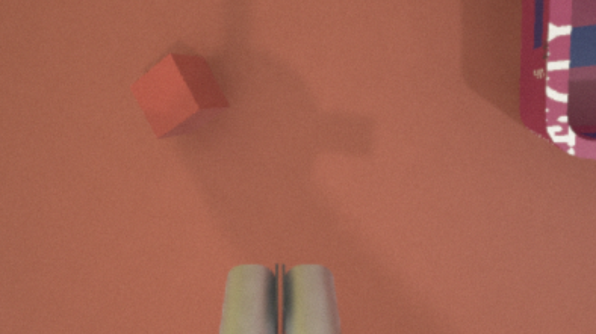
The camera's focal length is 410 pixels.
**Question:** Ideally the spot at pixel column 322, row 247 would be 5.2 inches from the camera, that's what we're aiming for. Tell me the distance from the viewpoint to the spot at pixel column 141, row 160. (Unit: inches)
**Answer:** roughly 10.5 inches

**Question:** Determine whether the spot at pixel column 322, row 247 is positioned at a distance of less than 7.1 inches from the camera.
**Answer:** no

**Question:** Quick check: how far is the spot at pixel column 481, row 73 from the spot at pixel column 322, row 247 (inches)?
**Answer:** roughly 4.7 inches

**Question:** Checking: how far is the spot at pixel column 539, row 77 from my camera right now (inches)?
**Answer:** roughly 5.8 inches

